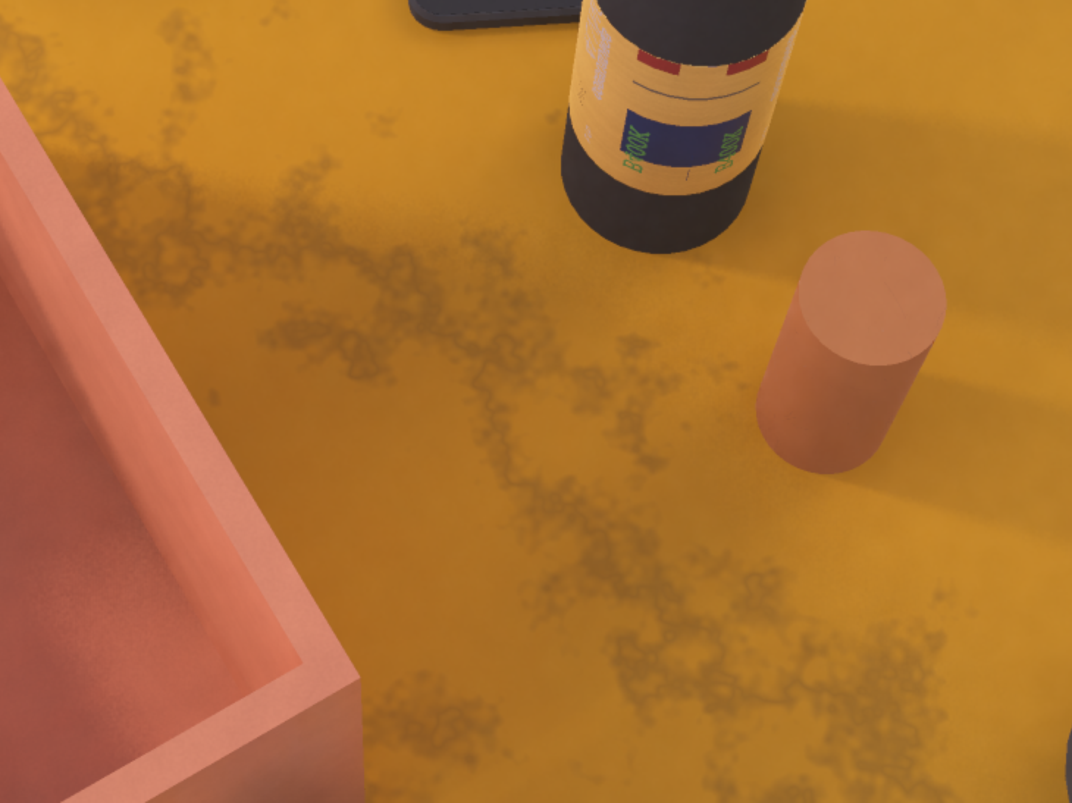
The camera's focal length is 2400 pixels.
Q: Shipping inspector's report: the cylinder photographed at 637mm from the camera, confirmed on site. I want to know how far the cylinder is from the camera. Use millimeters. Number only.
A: 637
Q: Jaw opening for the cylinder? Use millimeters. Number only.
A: 38
